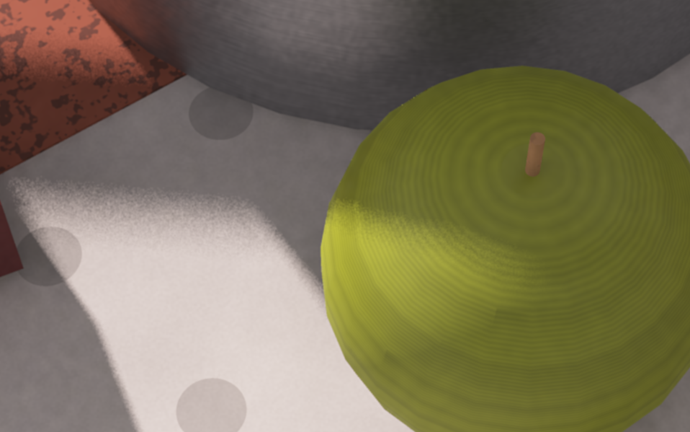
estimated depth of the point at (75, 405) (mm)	362
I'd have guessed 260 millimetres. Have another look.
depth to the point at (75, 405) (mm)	362
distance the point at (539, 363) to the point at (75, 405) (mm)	104
